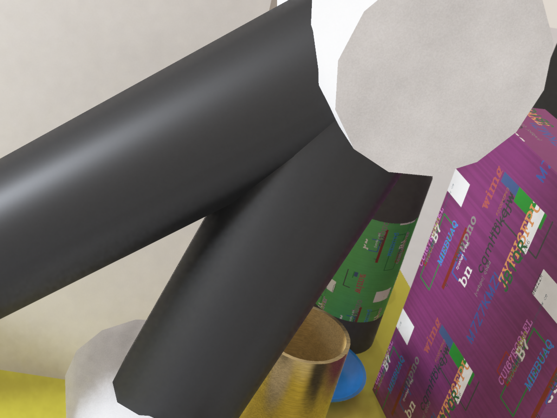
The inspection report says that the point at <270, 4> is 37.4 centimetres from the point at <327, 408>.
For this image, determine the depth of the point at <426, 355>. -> ~79.6 centimetres
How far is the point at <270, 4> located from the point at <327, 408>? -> 37.4 centimetres
